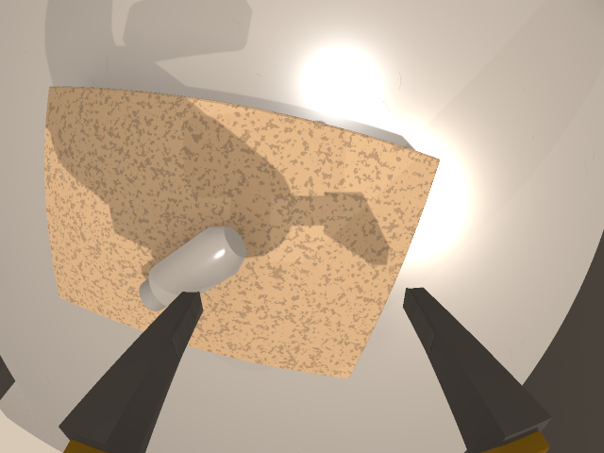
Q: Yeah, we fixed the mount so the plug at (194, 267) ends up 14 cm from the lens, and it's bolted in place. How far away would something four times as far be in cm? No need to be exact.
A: 56 cm
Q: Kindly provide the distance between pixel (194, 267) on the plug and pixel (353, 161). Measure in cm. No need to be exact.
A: About 10 cm
